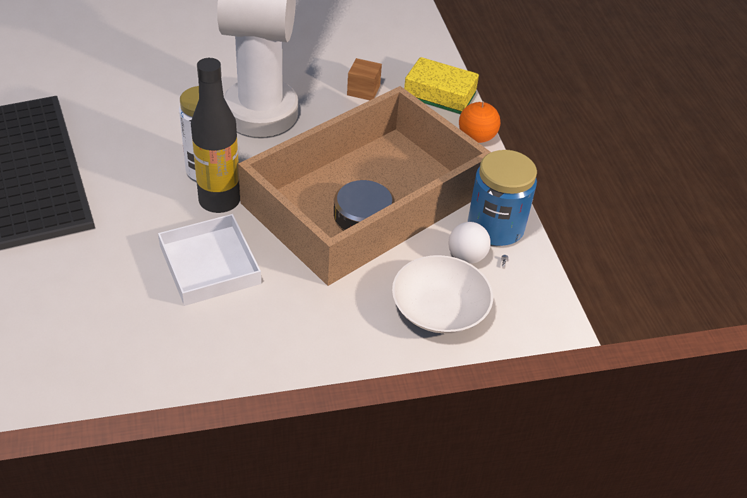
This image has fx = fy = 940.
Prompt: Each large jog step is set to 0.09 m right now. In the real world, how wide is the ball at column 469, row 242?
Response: 0.05 m

